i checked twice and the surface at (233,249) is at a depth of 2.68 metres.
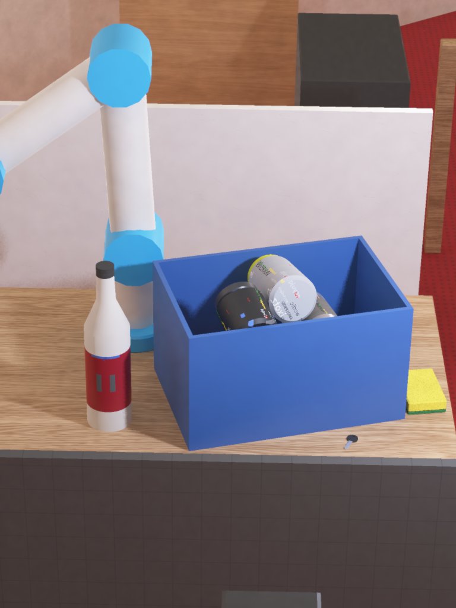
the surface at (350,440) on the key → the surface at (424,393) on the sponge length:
0.13 metres
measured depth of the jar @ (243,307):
2.05 metres
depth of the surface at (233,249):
2.68 metres
